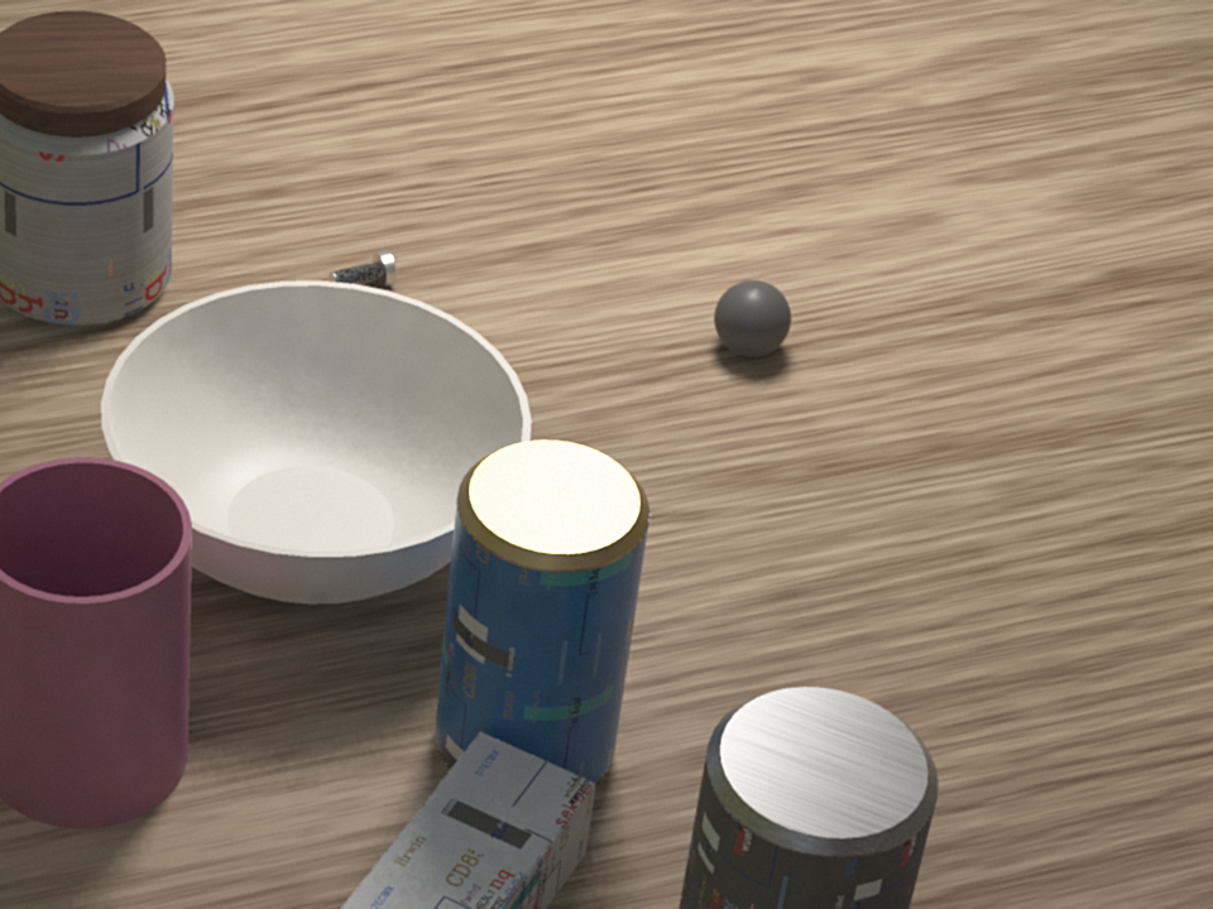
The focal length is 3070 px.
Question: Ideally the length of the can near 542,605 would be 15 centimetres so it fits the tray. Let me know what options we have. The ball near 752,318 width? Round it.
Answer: Around 3 centimetres.

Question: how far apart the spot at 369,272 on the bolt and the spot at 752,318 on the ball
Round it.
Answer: Around 17 centimetres.

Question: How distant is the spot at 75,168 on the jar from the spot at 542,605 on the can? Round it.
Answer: Around 32 centimetres.

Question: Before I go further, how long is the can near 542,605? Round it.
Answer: Around 11 centimetres.

